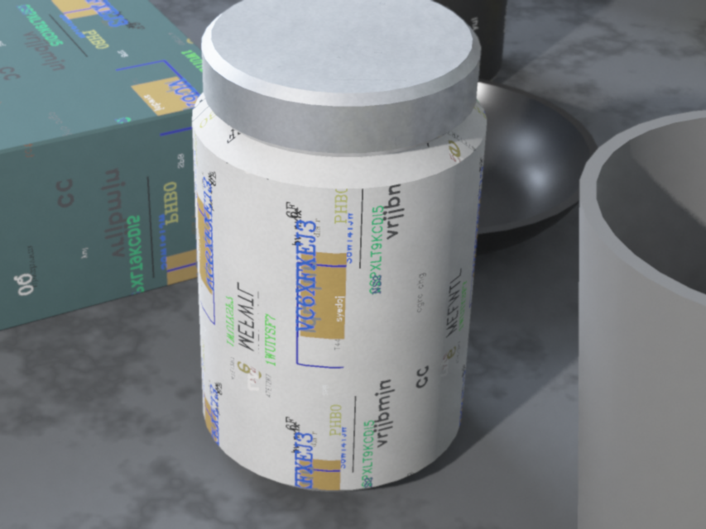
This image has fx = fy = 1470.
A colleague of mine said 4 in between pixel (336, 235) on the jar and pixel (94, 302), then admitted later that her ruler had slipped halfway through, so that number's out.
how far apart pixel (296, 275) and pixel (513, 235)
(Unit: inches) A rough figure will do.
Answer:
~5 in
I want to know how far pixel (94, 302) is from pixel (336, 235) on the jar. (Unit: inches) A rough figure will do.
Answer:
~5 in
